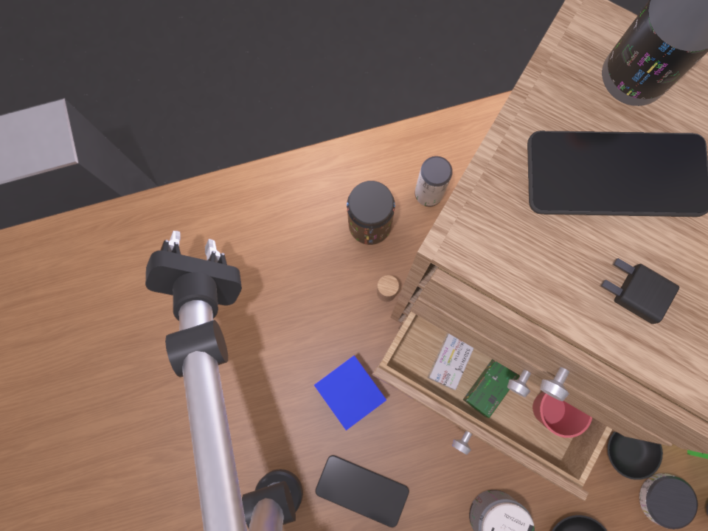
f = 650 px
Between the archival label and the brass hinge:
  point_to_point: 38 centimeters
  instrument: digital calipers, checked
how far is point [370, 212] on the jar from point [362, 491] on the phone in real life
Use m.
roughly 0.475 m

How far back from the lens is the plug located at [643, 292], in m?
roughly 0.541 m

